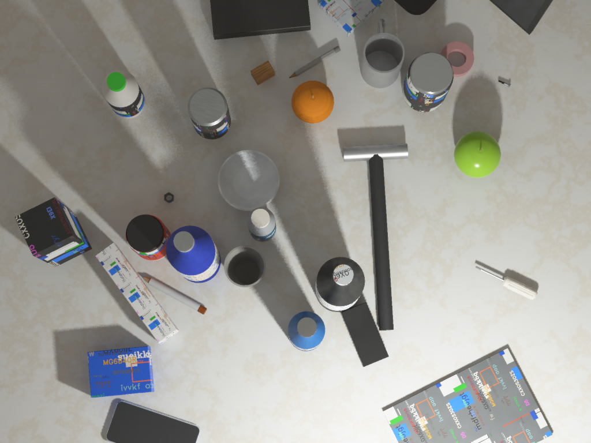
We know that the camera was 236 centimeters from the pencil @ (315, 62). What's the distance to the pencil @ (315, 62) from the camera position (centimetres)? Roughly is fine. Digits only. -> 236
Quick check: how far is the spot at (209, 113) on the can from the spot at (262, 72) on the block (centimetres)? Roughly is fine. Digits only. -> 16
